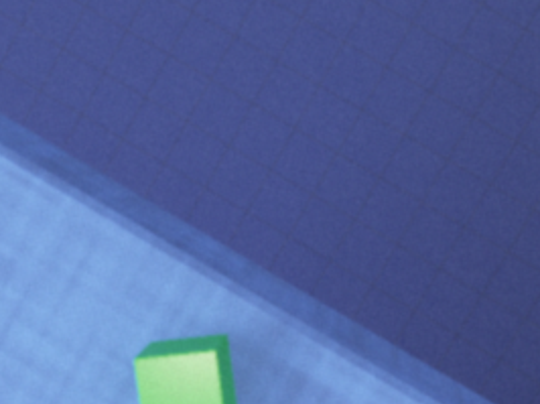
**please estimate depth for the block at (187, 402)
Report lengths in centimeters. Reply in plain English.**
It's about 16.7 cm away.

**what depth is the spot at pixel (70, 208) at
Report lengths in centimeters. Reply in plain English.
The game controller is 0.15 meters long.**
I'd say 18 cm.

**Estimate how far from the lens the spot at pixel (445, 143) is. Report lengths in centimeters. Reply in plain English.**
Roughly 84.8 cm.

